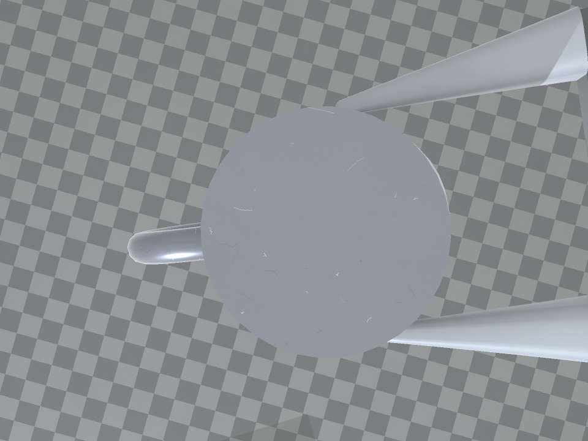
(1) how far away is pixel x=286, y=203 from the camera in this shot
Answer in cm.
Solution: 25 cm.
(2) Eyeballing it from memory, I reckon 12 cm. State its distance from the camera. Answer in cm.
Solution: 25 cm.
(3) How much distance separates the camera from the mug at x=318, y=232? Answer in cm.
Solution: 25 cm.
